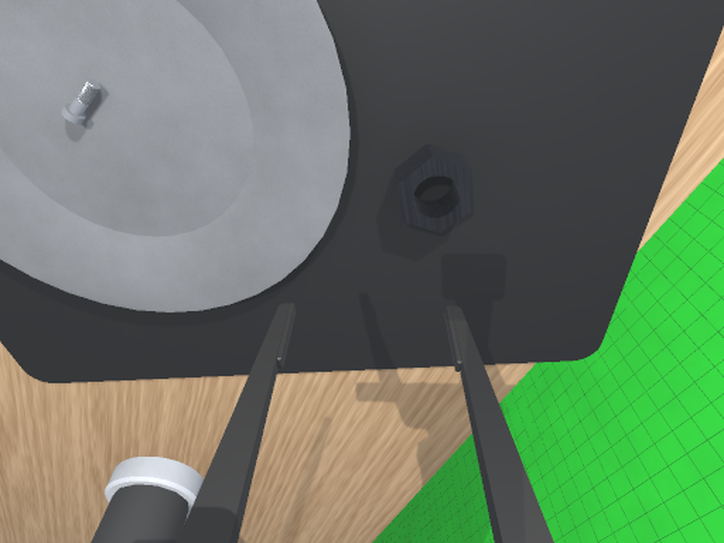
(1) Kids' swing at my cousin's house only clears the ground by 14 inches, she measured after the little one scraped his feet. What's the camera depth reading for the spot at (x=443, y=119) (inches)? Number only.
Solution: 8.6
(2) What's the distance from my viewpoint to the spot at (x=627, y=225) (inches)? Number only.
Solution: 10
